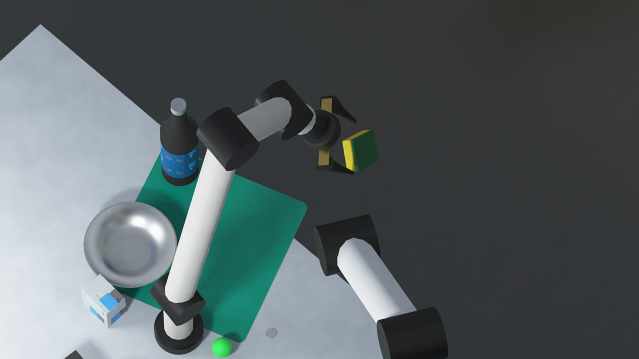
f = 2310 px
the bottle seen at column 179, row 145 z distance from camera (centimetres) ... 451
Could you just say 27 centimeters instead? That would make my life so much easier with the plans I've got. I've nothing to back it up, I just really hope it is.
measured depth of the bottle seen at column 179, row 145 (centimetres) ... 451
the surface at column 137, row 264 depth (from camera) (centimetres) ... 460
